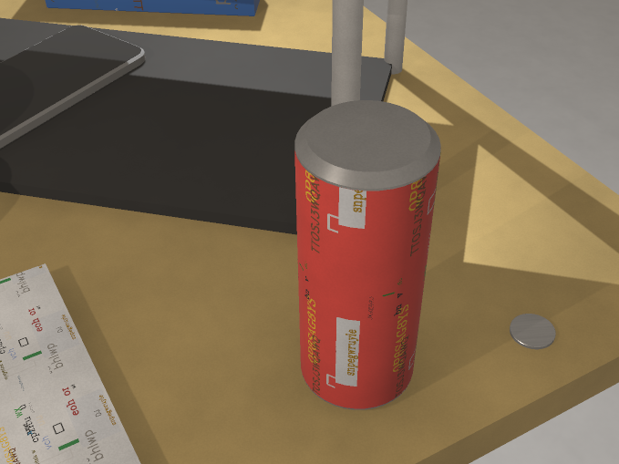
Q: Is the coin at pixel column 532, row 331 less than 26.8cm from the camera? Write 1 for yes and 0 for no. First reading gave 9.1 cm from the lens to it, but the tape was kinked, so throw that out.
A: 0
